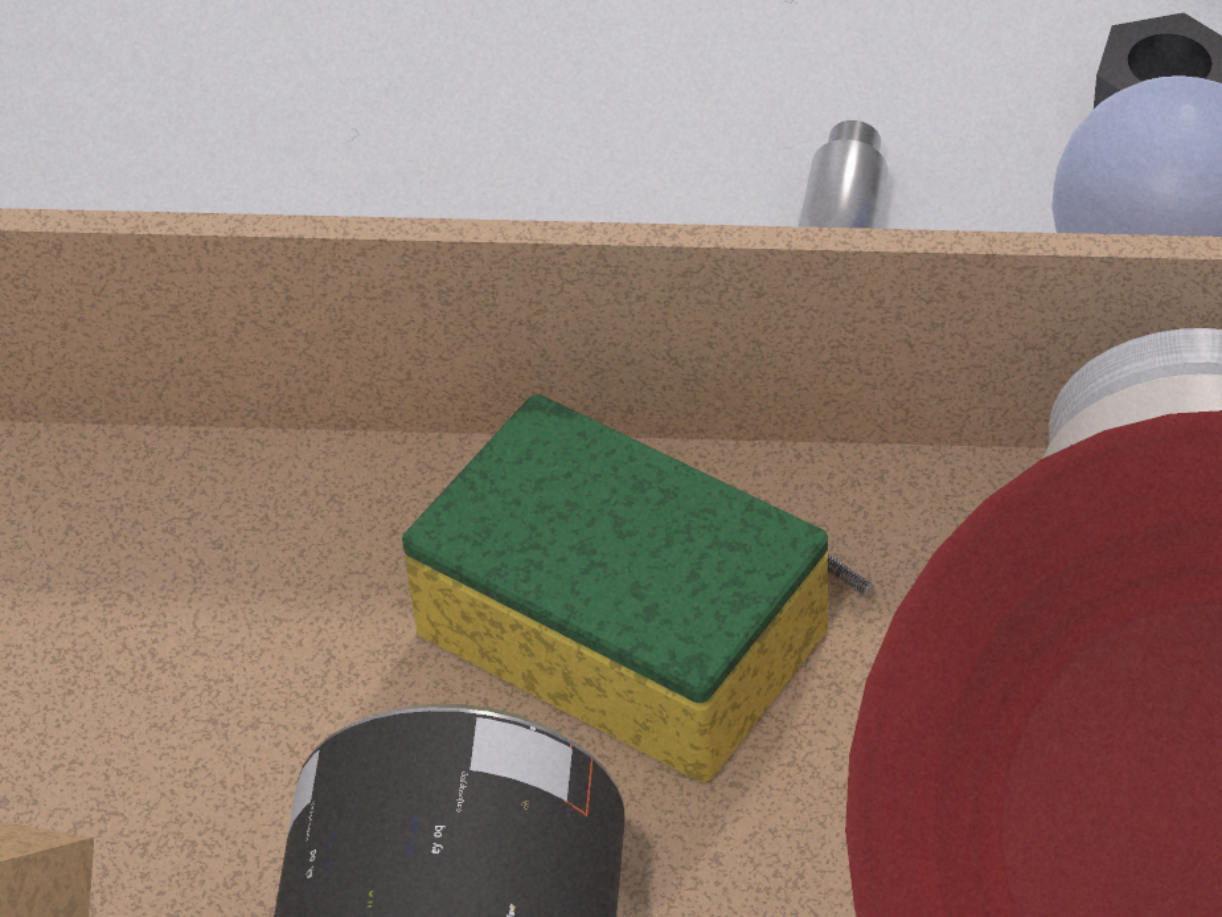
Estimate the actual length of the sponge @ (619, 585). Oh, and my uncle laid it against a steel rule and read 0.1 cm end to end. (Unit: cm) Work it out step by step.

0.1 cm can't be right, so I'll go by the picture.
Distance ≈ 75.1 cm
Endpoints: (443, 490), (793, 672)
Size in the image = sqrt((793 - 443)^2 + (672 - 490)^2) = 394 px
Focal length ≈ 3070 px
Real size = distance * size in the image / focal length = 75.1 * 394 / 3070 = 9.6 cm
